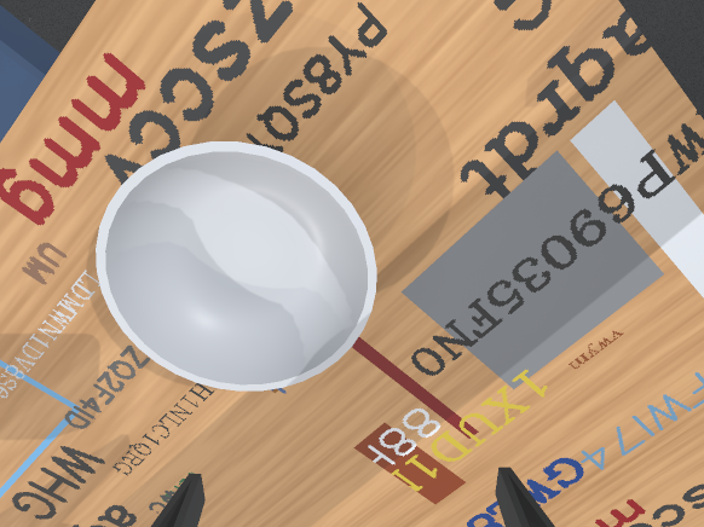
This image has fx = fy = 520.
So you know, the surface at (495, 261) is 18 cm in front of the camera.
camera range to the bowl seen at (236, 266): 18 cm
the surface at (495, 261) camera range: 18 cm
